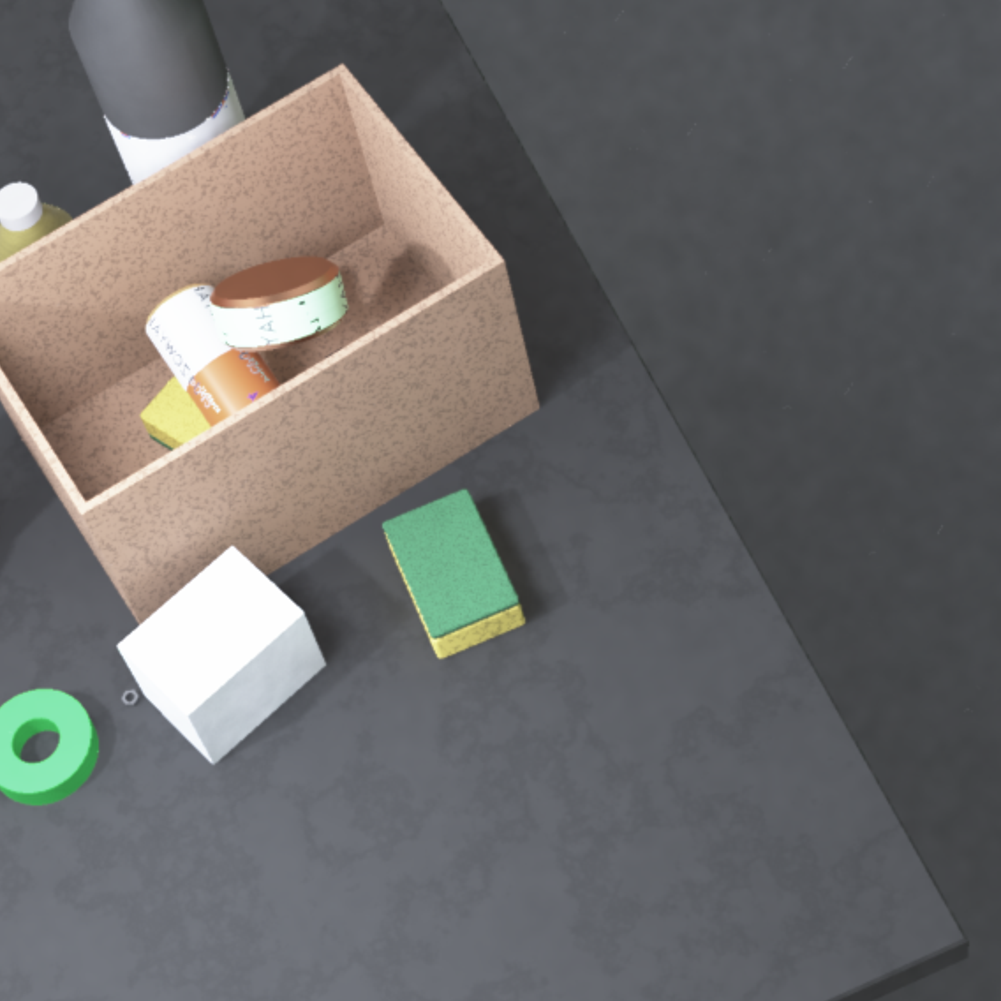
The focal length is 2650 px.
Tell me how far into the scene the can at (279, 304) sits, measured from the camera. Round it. Around 1.7 m
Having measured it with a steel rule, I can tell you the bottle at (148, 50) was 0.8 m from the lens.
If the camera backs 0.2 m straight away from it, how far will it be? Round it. 1 m
